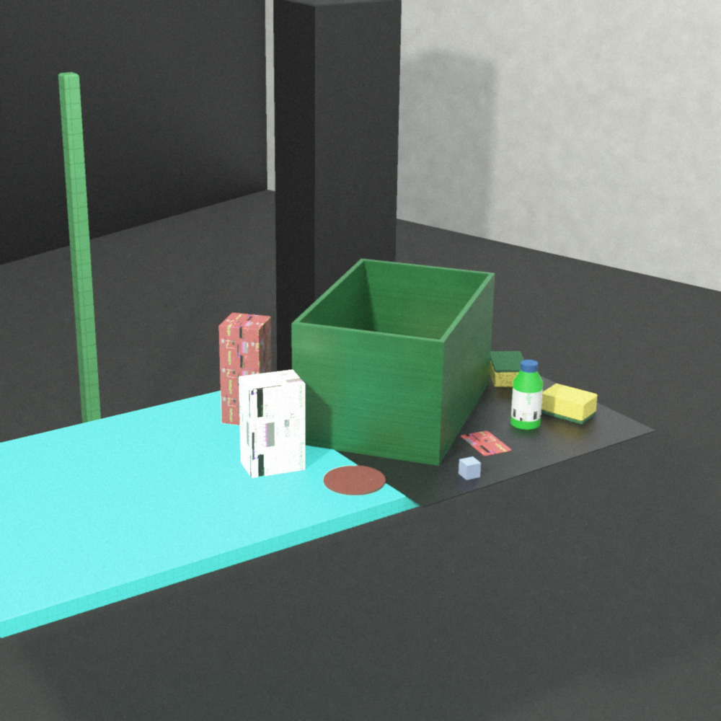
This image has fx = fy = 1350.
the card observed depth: 233 centimetres
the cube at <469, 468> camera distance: 219 centimetres
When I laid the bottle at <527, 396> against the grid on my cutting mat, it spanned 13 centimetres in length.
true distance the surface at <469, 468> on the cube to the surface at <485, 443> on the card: 15 centimetres
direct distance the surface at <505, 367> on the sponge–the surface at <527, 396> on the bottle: 21 centimetres
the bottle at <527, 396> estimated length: 13 centimetres
